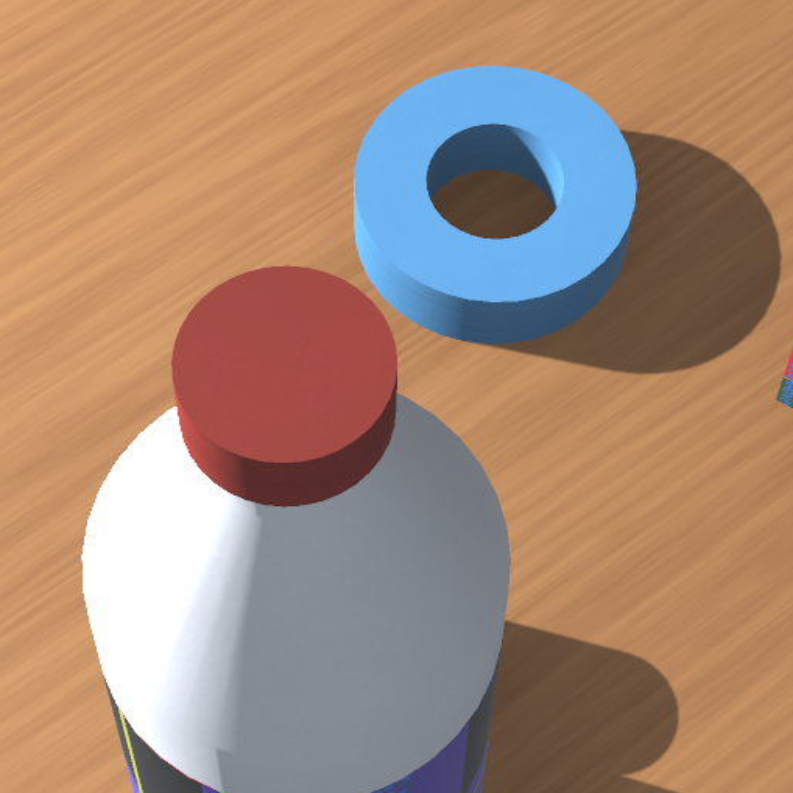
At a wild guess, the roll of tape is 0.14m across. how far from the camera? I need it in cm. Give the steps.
Physical size ≈ 6.5 cm
Endpoints: (354, 204), (634, 204)
Apparent size = 634 - 354 = 280 px
Focal length ≈ 2350 px
Depth = focal length × physical size / apparent size = 2350 × 6.5 / 280 = 54.6 cm
